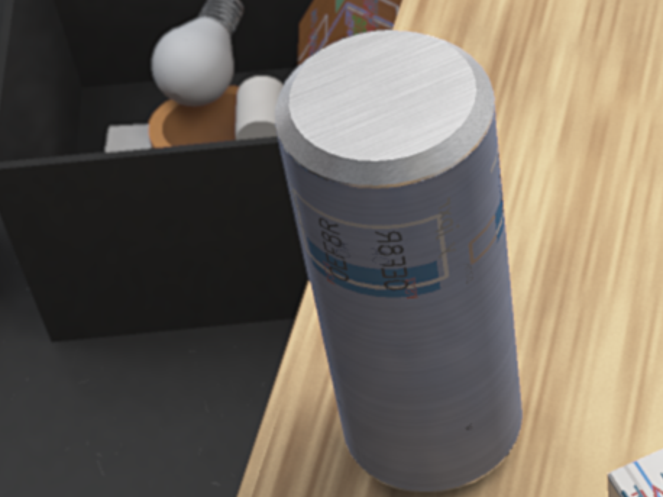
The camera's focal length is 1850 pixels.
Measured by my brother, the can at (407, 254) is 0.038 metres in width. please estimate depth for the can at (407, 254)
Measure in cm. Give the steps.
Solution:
Actual span = 3.8 cm (as stated)
Opposite edges: (310, 283), (505, 240)
Apparent span = √((505 - 310)² + (283 - 240)²) = 200 px
Depth = focal length · actual span / apparent span = 1850 · 3.8 / 200 = 35.1 cm
